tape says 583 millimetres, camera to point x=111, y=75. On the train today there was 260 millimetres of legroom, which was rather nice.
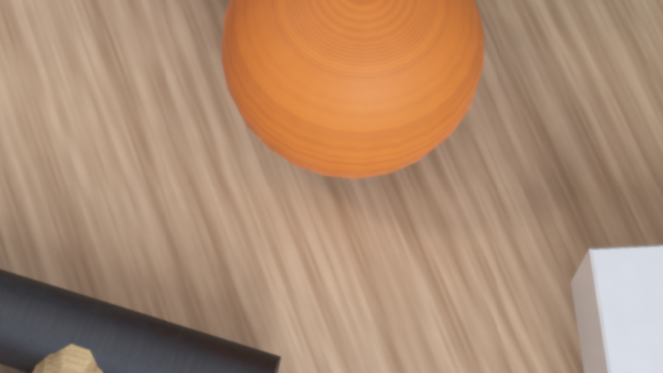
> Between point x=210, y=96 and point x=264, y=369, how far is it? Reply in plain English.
From point x=264, y=369 to point x=210, y=96 it is 103 millimetres.
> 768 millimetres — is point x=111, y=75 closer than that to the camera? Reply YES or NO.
YES
